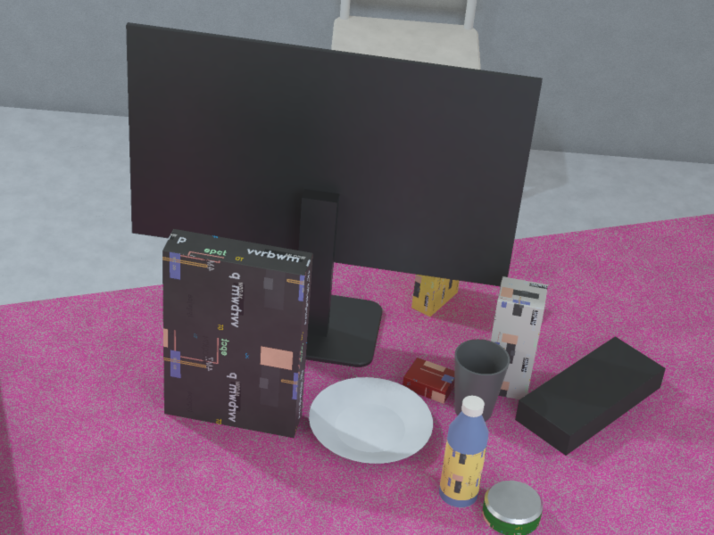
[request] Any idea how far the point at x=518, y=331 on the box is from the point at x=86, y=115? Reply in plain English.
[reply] roughly 2.8 m
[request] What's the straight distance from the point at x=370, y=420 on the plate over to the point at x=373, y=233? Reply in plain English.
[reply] Estimated: 0.3 m.
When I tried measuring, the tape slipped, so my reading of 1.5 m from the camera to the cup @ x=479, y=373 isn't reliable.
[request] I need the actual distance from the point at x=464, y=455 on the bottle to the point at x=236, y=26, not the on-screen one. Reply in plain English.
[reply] 2.7 m or so.
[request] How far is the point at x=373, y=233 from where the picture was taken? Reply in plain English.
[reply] The camera is 2.2 m from the point at x=373, y=233.
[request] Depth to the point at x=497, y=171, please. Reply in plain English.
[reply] 2.1 m from the camera.
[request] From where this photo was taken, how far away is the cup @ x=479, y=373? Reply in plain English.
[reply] 2.2 m, roughly.
